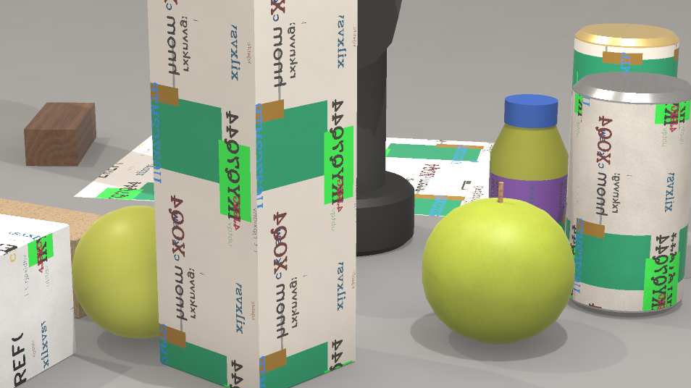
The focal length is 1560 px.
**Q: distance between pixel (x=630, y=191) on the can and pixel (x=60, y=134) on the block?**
It comes to 473 millimetres.

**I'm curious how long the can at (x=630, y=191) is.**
Roughly 131 millimetres at its longest.

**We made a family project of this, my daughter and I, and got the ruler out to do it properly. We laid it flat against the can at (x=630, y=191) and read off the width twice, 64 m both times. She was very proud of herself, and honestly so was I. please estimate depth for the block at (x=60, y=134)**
Its depth is about 1098 millimetres.

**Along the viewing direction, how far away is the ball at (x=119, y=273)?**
It's roughly 747 millimetres from the lens.

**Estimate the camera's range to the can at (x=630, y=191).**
Depth: 809 millimetres.

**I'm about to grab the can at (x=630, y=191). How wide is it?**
64 m can't be right. It looks like about 64 millimetres.

